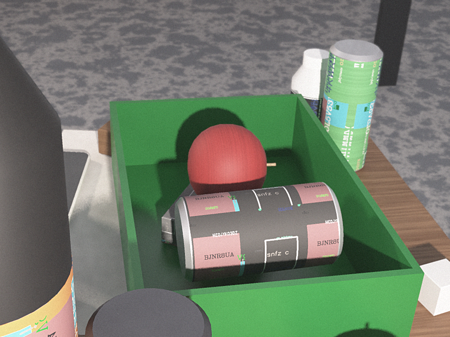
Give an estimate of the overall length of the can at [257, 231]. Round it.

13 centimetres.

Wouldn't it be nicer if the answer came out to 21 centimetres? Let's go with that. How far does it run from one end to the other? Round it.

13 centimetres.

